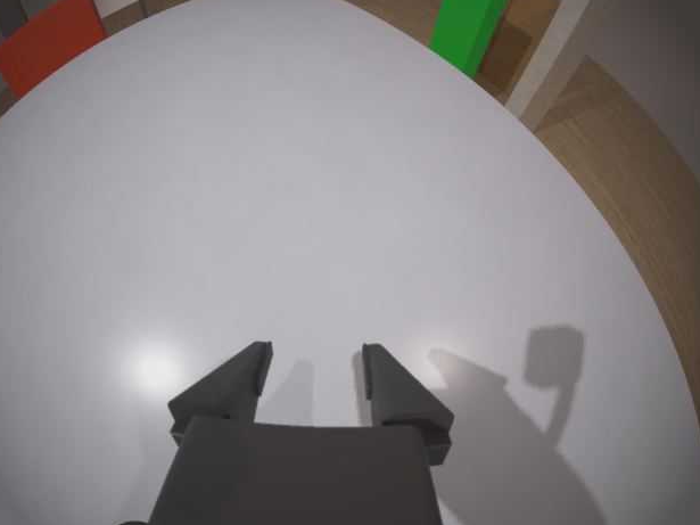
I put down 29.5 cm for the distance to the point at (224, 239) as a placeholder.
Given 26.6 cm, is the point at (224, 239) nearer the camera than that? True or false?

True.

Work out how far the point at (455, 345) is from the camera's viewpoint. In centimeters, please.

Around 20.7 cm.

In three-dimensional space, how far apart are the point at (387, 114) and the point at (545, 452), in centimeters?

Around 35.5 cm.

